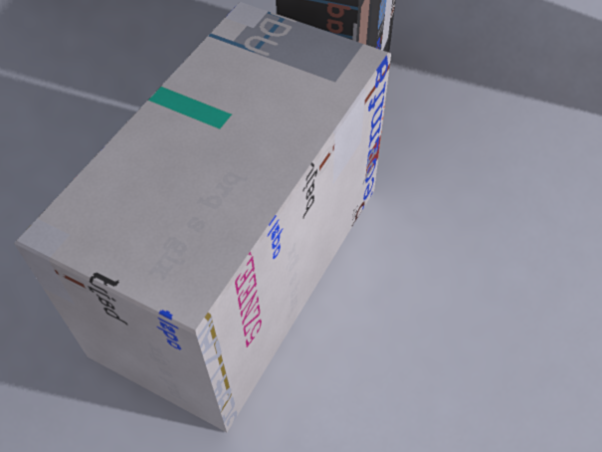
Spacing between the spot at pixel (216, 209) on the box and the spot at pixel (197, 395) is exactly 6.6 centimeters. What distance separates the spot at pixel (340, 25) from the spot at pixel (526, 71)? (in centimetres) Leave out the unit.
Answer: 14
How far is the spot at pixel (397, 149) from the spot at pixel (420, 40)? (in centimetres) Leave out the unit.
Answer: 8.1
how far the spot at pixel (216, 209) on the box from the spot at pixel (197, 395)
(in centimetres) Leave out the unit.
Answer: 6.6
